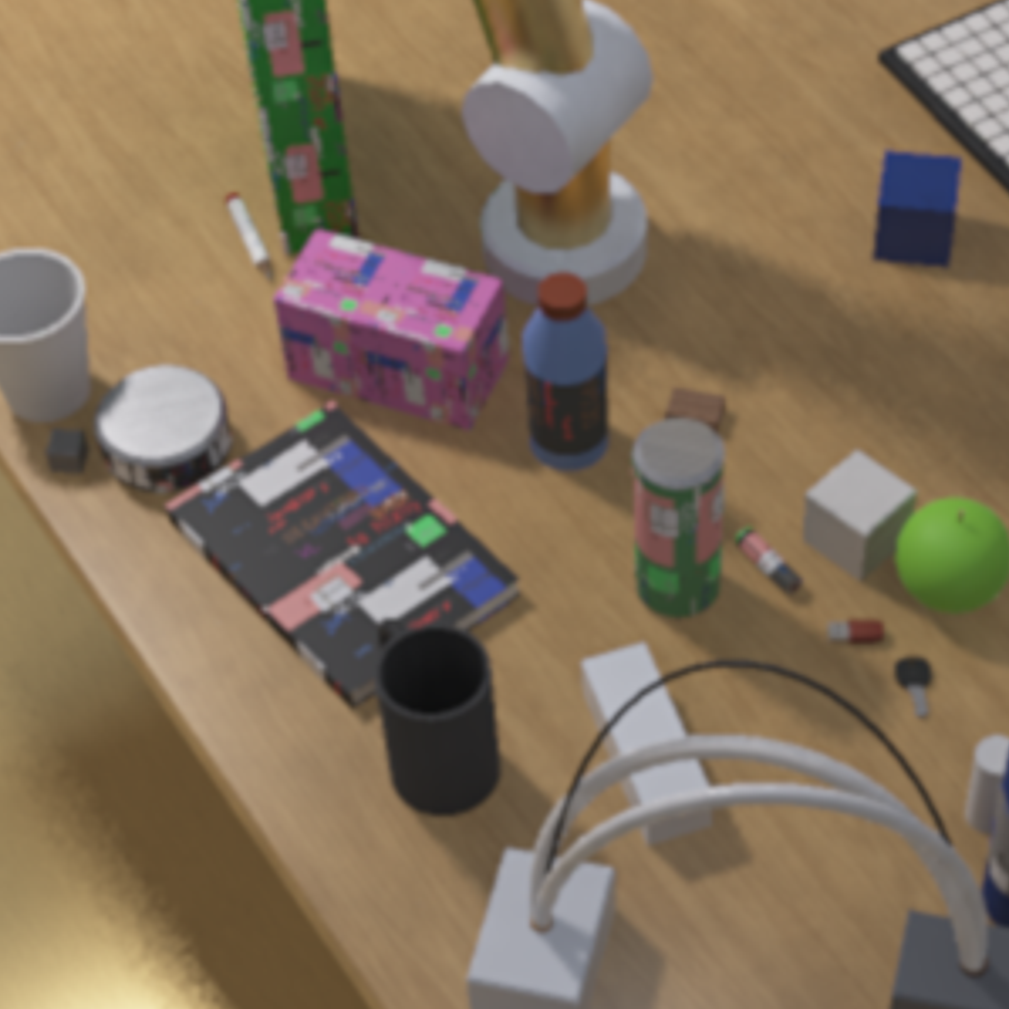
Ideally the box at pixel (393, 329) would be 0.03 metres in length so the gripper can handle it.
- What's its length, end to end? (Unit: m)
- approximately 0.15 metres
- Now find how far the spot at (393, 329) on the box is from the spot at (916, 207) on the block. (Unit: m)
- approximately 0.36 metres
